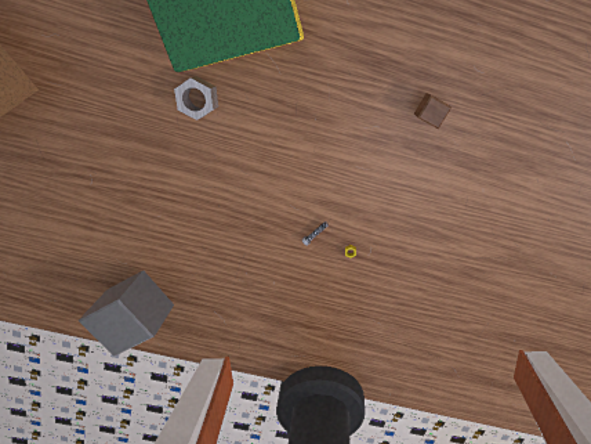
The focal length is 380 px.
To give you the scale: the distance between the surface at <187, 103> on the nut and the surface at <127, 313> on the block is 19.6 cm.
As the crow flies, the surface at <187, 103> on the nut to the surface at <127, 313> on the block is 19.6 cm.
